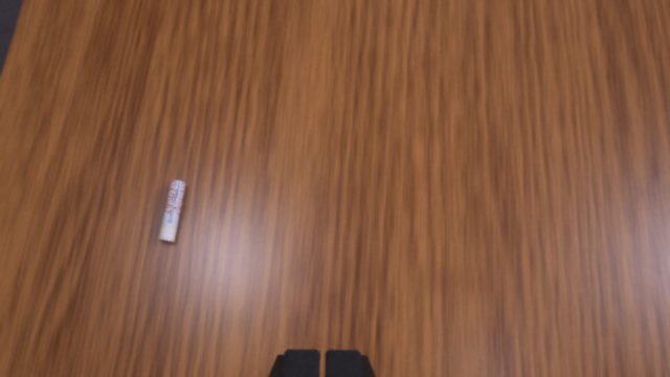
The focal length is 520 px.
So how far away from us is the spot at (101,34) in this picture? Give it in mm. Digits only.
422
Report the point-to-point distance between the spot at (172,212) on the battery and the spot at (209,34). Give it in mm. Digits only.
155
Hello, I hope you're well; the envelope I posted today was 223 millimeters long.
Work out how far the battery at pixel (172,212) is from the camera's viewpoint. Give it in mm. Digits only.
368
